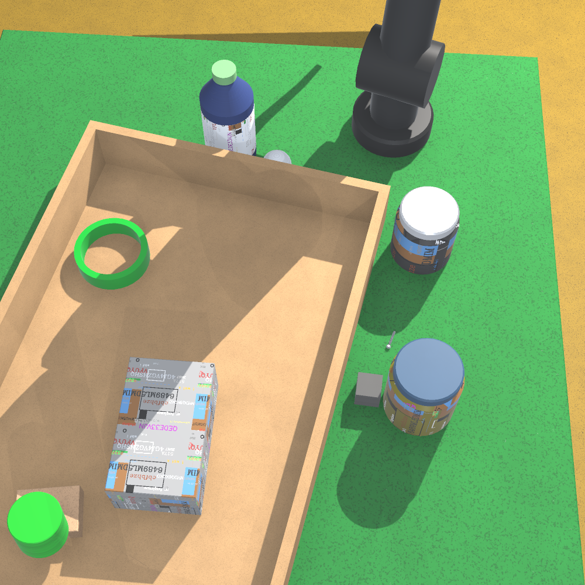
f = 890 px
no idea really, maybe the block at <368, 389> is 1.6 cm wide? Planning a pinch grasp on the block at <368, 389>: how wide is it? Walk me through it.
Depth ≈ 102.7 cm
Edge pixels: (356, 388), (380, 391)
Size in the image = √((380 - 356)² + (391 - 388)²) = 24 px
Real size = depth × size in the image / focal length = 102.7 × 24 / 890 = 2.8 cm
